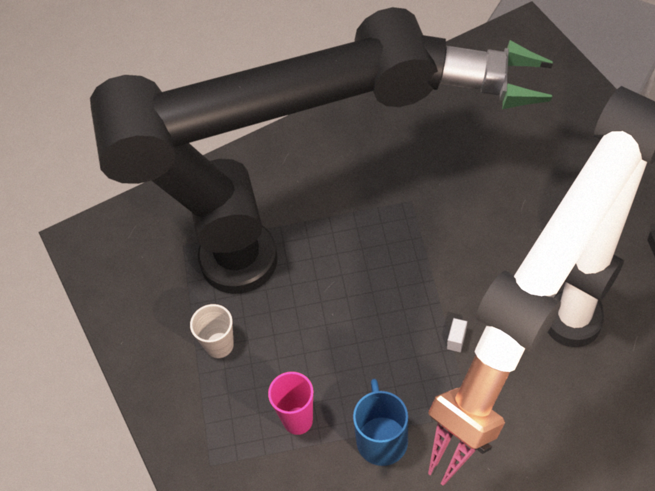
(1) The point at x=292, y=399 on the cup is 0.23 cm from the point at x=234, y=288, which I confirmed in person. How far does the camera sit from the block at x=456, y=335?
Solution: 1.57 m.
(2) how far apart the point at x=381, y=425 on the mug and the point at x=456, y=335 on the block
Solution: 0.19 m.
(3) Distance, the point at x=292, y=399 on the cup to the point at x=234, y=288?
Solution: It looks closer to 0.23 m, so I'd double-check that 0.23 cm.
